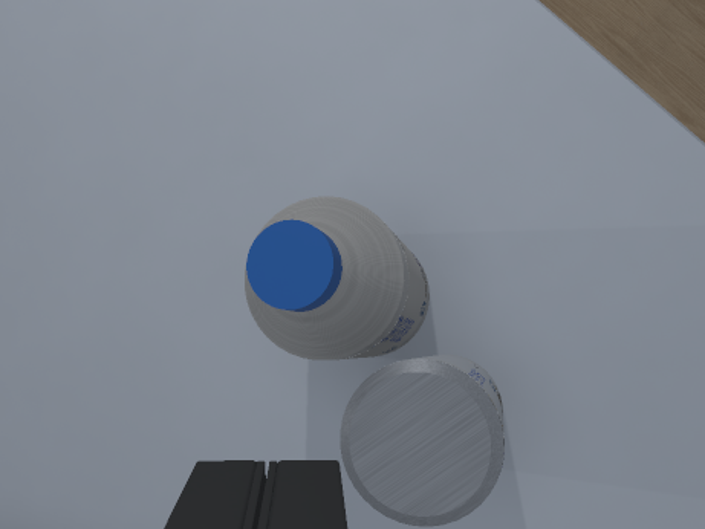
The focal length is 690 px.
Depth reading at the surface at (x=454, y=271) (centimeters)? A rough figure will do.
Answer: Somewhere near 36 centimetres.
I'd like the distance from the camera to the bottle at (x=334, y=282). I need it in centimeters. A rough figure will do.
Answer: Depth: 23 centimetres.
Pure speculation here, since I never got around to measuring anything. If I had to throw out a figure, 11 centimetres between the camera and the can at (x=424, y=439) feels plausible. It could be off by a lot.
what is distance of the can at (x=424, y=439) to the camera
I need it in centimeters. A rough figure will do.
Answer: That's 22 centimetres.
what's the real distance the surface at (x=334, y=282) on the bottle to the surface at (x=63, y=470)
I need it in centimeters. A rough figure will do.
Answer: Estimated: 25 centimetres.
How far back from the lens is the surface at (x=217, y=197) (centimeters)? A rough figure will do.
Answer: Its depth is about 39 centimetres.
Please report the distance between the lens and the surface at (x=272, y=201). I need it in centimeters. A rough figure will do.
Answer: That's 38 centimetres.
